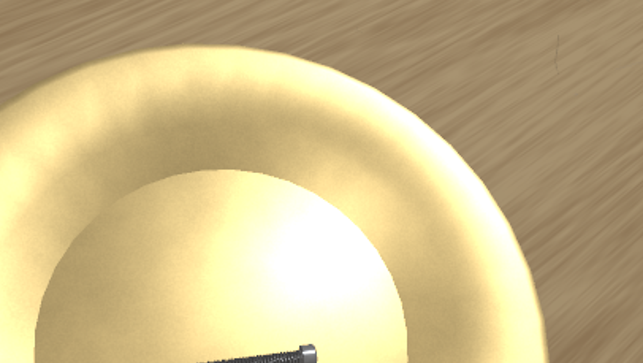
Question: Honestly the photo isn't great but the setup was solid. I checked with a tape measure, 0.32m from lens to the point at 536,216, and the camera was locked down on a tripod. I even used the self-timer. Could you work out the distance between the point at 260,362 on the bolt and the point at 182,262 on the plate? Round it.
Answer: Straight line: 0.05m.

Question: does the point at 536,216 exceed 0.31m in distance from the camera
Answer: yes

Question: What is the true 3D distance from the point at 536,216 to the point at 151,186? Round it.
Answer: It comes to 0.17m.

